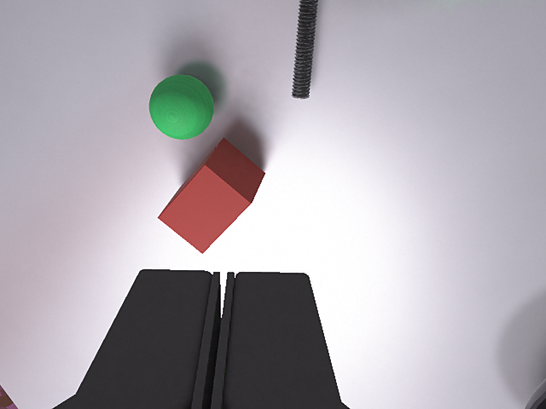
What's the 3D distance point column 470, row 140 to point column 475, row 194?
Around 0.033 meters.
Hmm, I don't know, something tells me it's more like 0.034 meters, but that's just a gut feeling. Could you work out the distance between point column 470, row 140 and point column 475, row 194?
Around 0.033 meters.
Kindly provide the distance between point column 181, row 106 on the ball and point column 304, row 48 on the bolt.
Around 0.07 meters.
